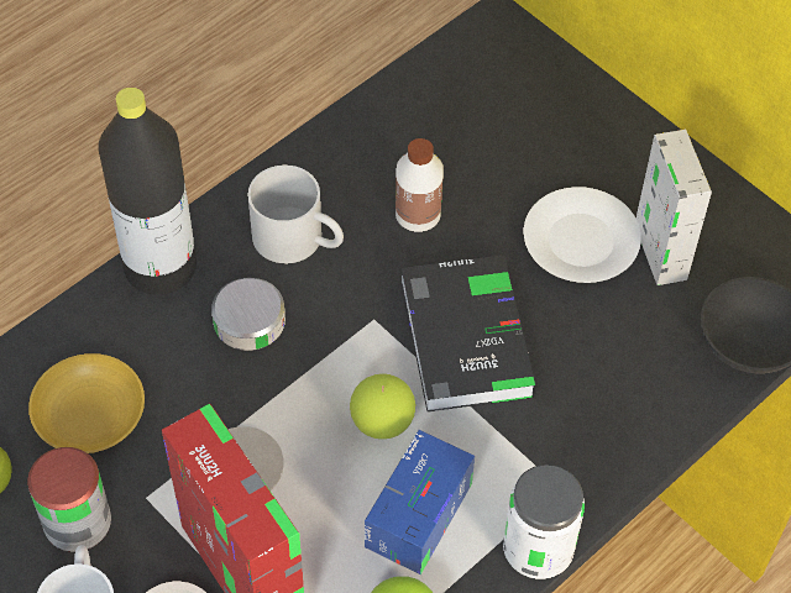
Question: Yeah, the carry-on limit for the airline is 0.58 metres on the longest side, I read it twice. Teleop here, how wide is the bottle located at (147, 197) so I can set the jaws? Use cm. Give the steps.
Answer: Distance from the camera ≈ 190.5 cm
Opposite edges: (109, 198), (184, 183)
Size in pixels = √((184 − 109)² + (198 − 183)²) = 76 px
Focal length ≈ 1710 px
Physical size = distance from the camera × size in pixels / focal length = 190.5 × 76 / 1710 = 8.5 cm
